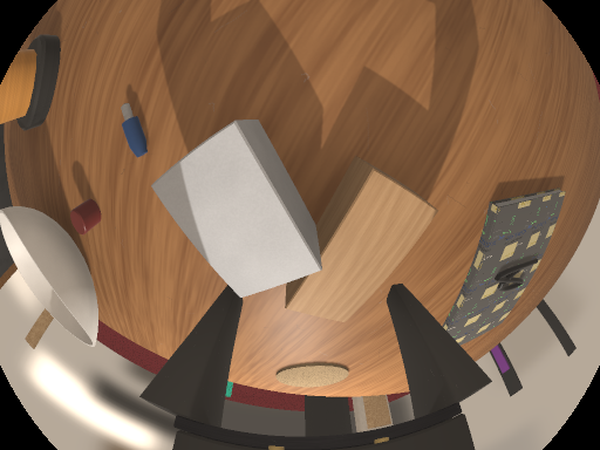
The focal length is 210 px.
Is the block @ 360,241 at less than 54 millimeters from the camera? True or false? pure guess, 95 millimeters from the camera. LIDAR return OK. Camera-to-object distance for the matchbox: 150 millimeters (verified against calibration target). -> false
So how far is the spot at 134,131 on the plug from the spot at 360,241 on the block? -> 125 millimeters
